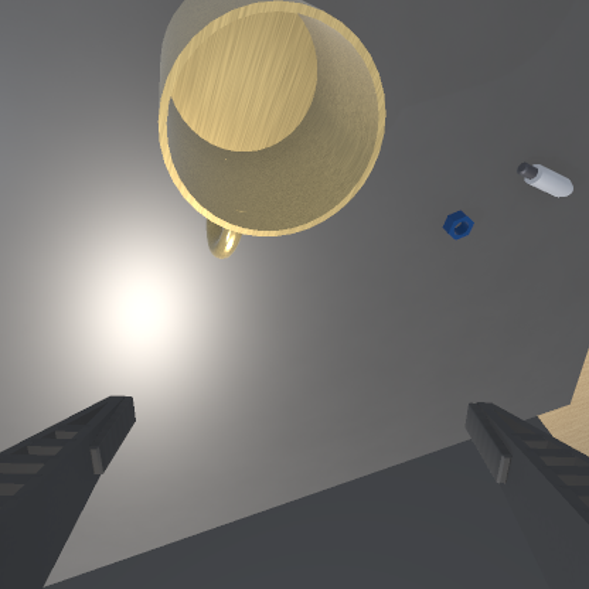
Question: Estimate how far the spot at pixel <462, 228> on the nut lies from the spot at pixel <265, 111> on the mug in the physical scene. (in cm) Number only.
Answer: 19

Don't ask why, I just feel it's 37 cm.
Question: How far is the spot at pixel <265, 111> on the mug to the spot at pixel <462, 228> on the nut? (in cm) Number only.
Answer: 19

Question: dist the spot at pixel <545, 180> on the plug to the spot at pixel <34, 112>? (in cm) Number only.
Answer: 34

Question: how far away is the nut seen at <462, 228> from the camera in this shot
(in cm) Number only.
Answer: 36

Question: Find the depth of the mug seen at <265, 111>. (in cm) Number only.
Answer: 26

